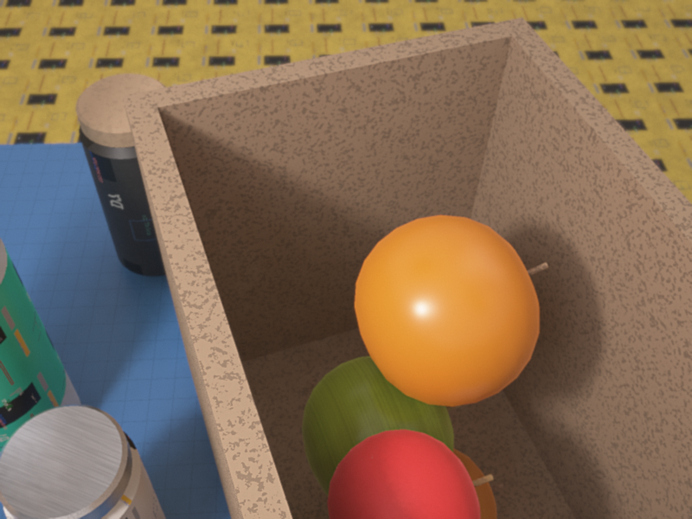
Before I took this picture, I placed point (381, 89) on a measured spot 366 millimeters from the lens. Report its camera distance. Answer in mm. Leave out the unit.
366
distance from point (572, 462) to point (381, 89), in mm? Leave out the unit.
232
